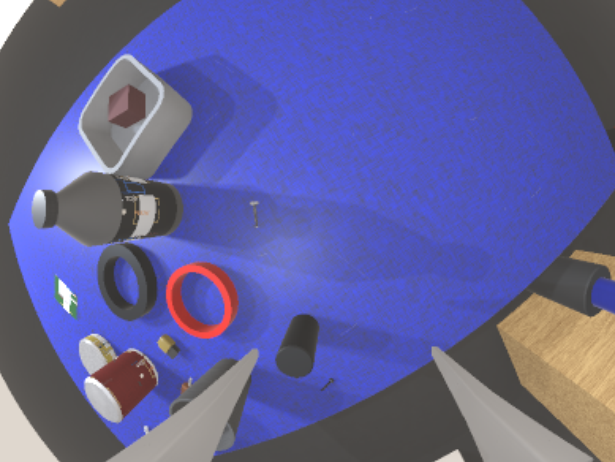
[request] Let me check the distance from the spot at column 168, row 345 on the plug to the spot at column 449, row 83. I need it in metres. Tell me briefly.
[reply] 0.511 m or so.
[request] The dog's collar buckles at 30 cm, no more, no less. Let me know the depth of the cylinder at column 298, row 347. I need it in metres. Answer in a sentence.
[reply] It's about 0.229 m away.
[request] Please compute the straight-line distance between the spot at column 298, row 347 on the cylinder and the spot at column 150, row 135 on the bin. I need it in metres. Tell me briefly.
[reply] 0.278 m
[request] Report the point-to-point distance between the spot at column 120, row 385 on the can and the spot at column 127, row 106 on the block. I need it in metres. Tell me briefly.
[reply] Around 0.363 m, point to point.
